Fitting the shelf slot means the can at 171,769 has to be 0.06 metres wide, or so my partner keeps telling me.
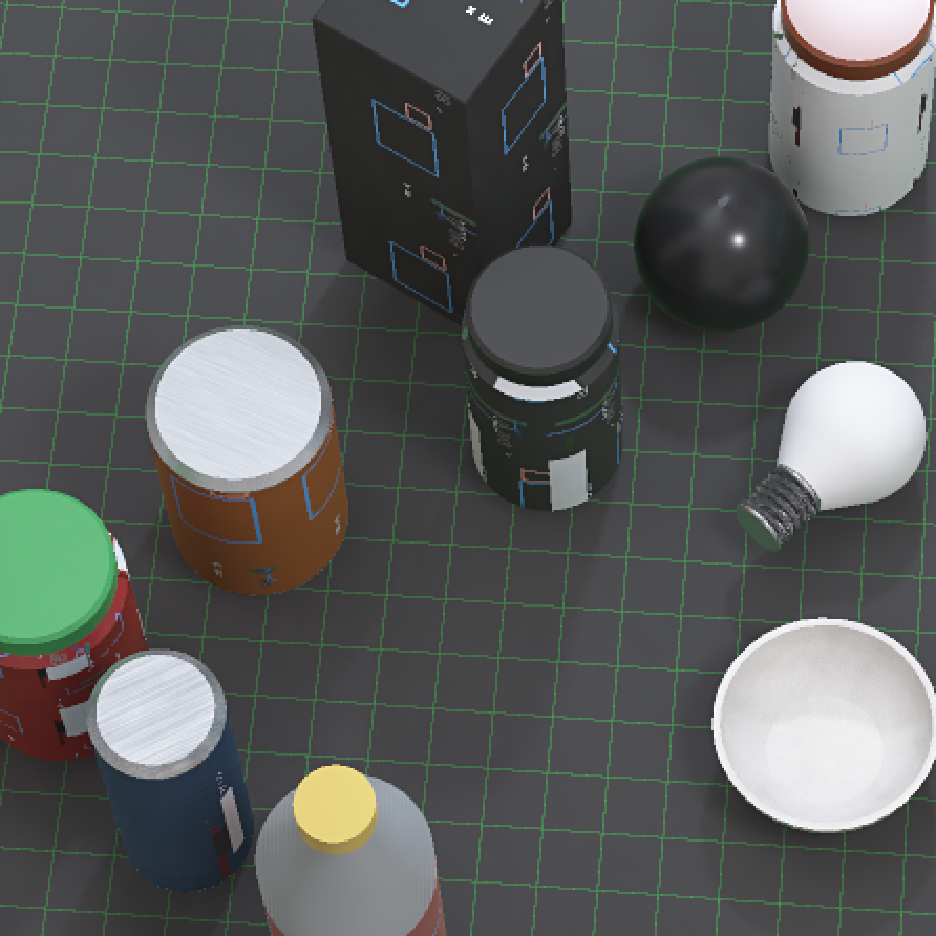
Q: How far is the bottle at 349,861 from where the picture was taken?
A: 1.7 metres.
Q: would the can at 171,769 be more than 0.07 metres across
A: No.
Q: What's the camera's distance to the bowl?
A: 1.89 metres.
